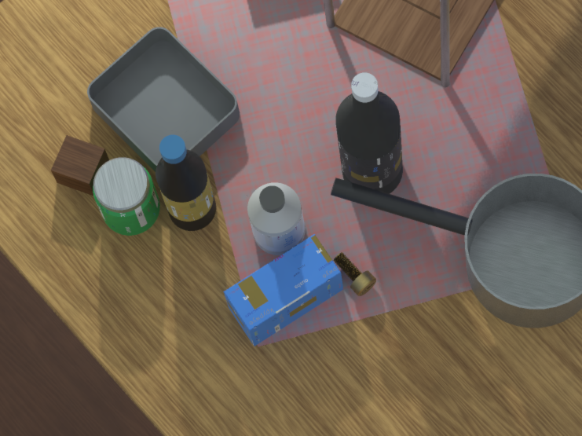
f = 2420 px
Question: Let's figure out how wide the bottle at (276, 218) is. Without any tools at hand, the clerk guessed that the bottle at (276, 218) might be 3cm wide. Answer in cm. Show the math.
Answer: Depth ≈ 290.6 cm
Endpoints: (250, 225), (301, 212)
Size in pixels = sqrt((301 - 250)^2 + (225 - 212)^2) = 53 px
Actual size = depth * size in pixels / focal length = 290.6 * 53 / 2420 = 6.4 cm
